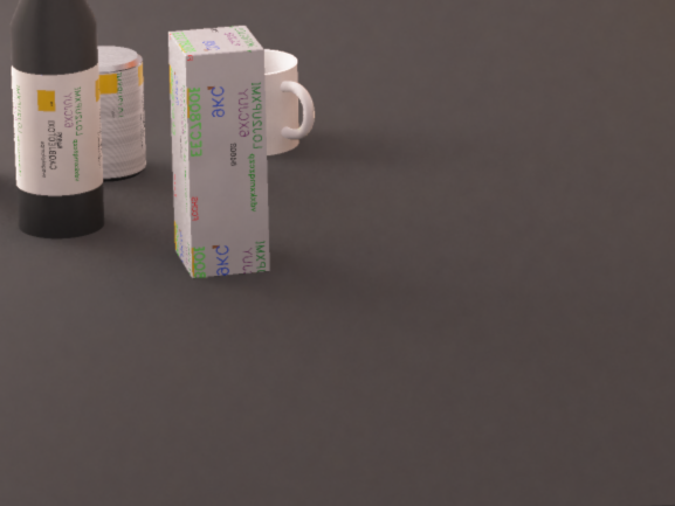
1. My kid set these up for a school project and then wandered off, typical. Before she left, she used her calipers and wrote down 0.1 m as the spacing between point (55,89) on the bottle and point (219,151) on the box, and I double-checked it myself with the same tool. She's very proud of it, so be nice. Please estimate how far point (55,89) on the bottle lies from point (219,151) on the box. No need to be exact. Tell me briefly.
0.1 m, going by the figure you gave.
